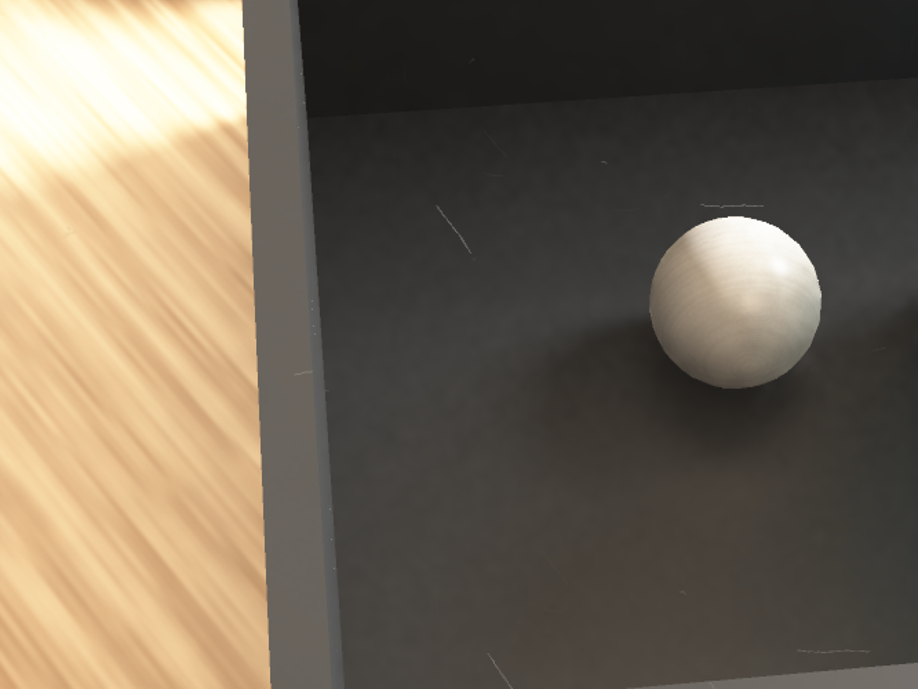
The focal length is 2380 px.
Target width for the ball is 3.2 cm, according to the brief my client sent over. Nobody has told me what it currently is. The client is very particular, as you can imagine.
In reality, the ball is 3.9 cm wide.
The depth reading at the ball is 53.5 cm.
